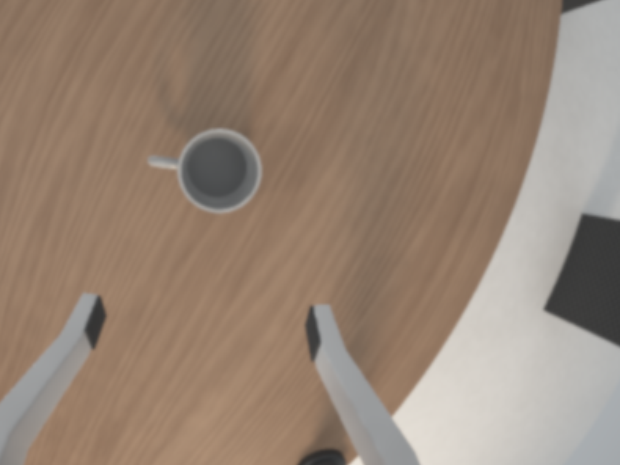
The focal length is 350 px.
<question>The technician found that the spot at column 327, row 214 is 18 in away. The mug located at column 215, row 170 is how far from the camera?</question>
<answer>Approx. 15.8 in.</answer>
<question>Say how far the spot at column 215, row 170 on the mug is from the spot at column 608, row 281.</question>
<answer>Approx. 76.5 in.</answer>
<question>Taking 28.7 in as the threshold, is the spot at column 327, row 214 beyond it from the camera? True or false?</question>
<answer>False.</answer>
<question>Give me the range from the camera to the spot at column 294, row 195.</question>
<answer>Approx. 17.3 in.</answer>
